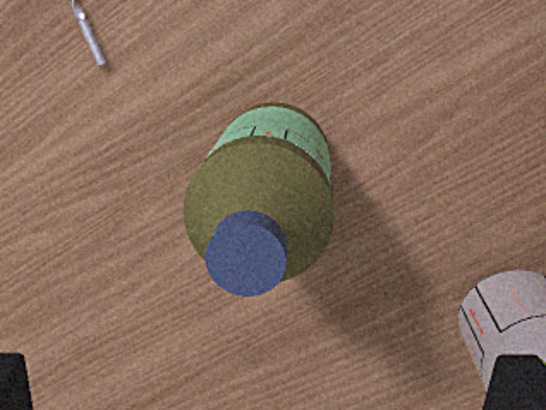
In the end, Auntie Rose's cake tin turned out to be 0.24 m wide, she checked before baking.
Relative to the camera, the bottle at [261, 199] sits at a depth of 0.216 m.
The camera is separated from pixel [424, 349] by 0.377 m.
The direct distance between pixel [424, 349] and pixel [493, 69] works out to 0.184 m.
